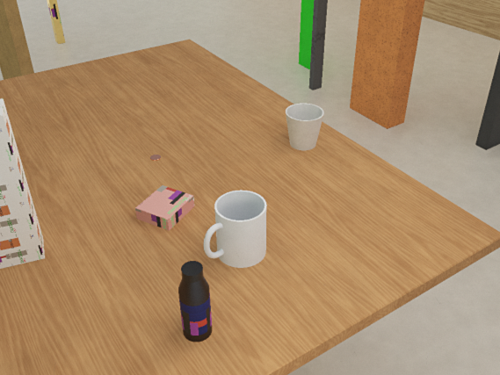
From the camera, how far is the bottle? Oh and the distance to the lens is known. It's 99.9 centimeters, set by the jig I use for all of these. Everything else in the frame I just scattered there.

99.9 centimeters.

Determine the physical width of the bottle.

About 5.5 centimeters.

